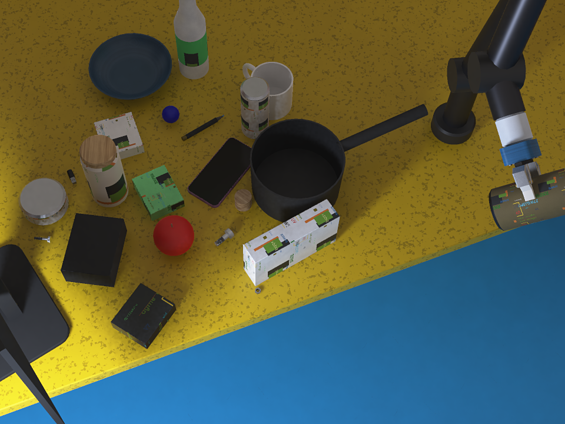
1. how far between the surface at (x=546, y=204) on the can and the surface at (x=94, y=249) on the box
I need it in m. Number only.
0.75
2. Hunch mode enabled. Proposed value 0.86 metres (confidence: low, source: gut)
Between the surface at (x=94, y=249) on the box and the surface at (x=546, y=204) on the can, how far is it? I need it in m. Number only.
0.75
